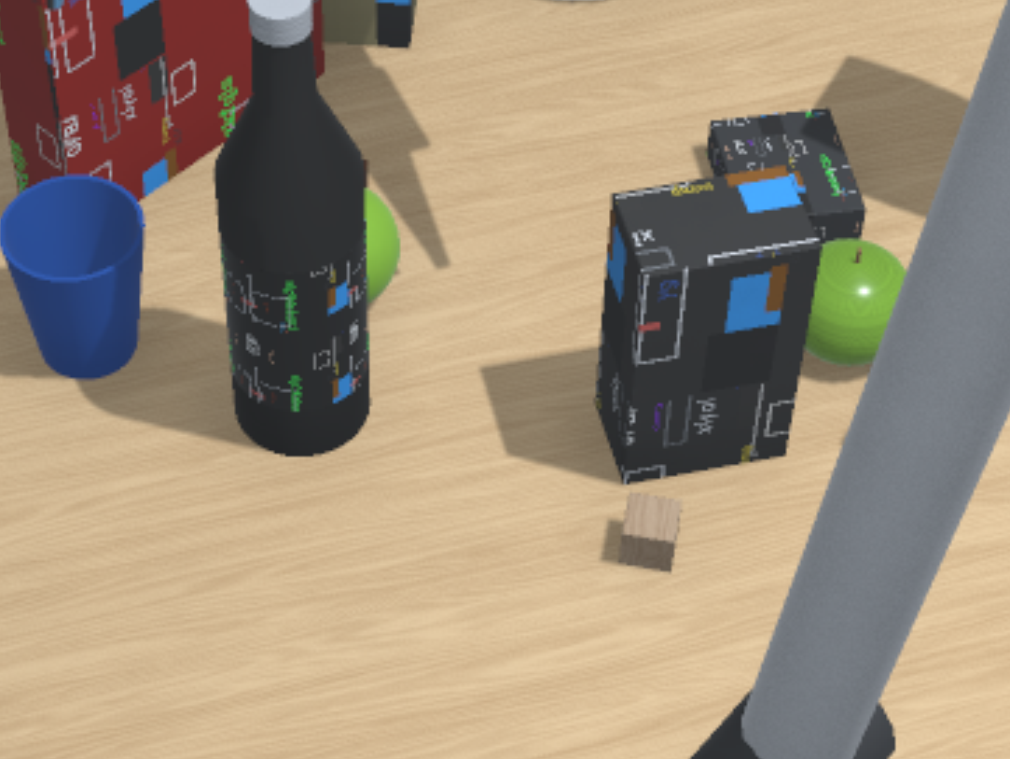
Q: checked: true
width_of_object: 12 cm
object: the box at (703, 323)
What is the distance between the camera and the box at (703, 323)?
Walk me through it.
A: Real size ≈ 12.0 cm, as given
Opposite edges: (601, 316), (808, 333)
Apparent size = sqrt((808 - 601)^2 + (333 - 316)^2) = 208 px
Focal length ≈ 2540 px
Depth = focal length * real size / apparent size = 2540 * 12.0 / 208 = 146.5 cm
